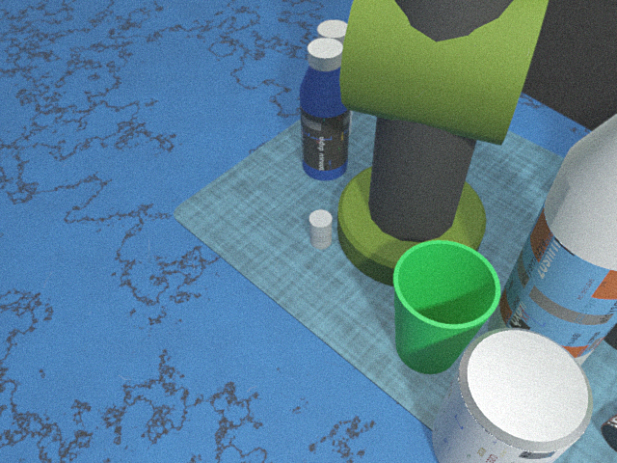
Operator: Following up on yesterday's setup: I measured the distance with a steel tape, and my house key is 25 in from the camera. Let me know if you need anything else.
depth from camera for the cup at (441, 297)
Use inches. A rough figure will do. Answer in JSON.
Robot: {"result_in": 17}
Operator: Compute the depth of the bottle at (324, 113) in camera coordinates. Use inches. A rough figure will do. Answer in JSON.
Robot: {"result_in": 20}
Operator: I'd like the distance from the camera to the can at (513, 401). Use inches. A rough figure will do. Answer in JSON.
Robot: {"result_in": 12}
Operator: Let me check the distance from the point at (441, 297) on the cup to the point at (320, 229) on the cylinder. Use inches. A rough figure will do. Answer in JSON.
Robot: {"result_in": 5}
